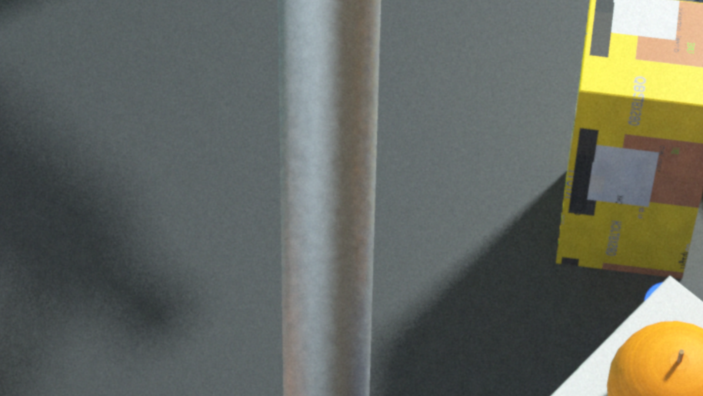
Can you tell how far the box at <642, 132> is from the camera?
1386 millimetres
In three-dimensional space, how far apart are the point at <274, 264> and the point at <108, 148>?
130 millimetres
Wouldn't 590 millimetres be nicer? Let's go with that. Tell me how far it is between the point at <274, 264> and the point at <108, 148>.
130 millimetres
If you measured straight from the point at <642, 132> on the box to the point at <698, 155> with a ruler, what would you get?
37 millimetres
